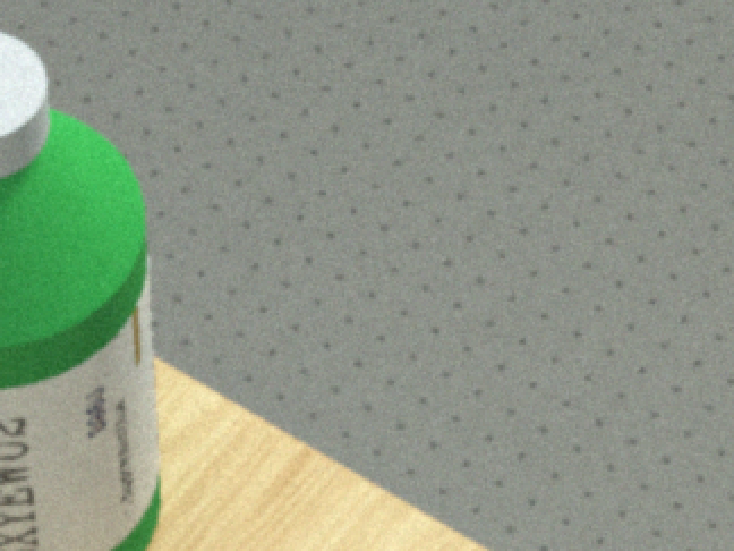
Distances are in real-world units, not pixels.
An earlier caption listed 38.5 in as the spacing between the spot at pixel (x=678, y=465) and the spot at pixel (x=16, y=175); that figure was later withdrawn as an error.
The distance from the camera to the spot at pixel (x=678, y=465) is 71.5 in.
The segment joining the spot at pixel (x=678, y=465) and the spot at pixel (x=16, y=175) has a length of 36.5 in.
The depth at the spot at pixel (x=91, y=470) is 38.2 in.
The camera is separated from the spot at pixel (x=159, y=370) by 41.3 in.
